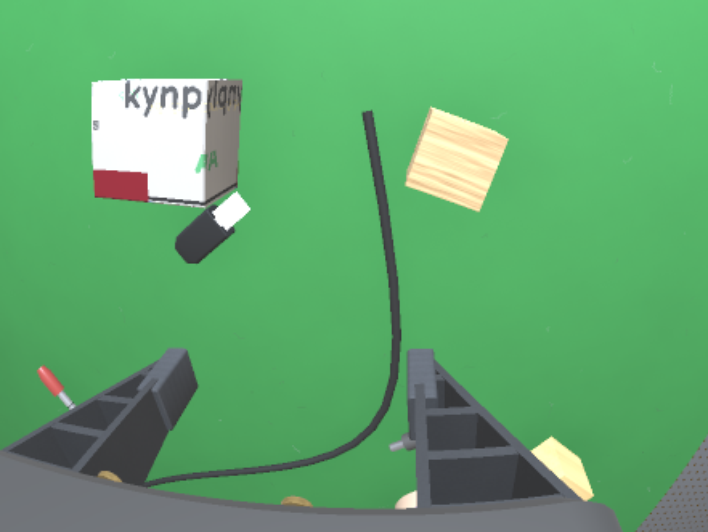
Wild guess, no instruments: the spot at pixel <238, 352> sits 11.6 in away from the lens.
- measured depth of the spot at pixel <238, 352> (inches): 10.4
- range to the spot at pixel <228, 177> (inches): 8.2
